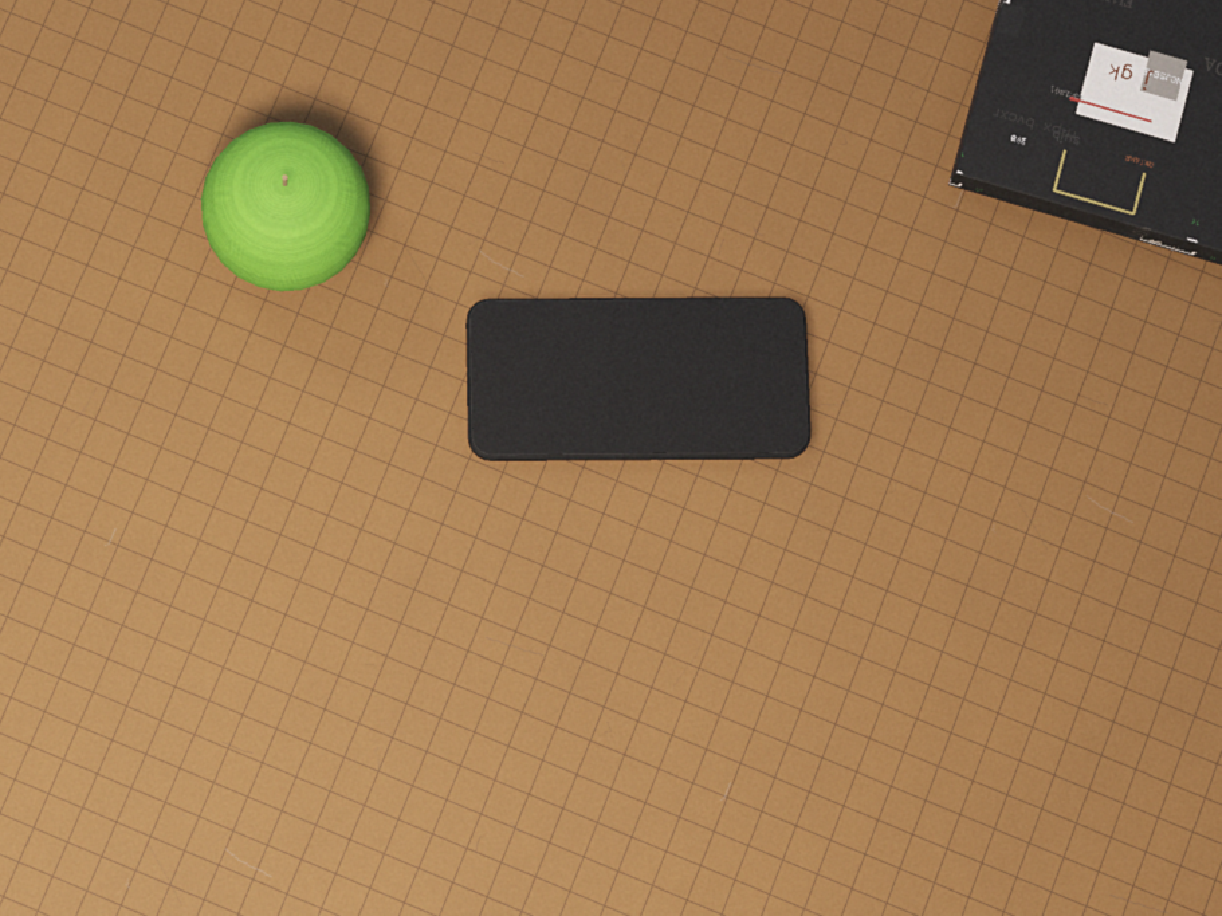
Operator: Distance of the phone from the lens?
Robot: ~1.67 meters
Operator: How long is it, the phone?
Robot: ~0.16 meters
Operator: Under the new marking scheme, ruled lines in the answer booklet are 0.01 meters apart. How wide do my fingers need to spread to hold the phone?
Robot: ~0.08 meters
